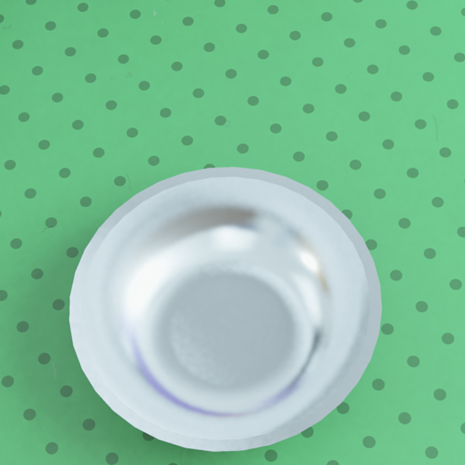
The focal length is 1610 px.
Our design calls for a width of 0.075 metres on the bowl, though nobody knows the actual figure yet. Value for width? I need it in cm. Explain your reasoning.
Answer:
Distance from the camera ~ 41.1 cm
Endpoints: (70, 315), (380, 303)
Span in the image = sqrt((380 - 70)**2 + (315 - 303)**2) = 310 px
Real span = distance from the camera * span in the image / focal length = 41.1 * 310 / 1610 = 7.9 cm
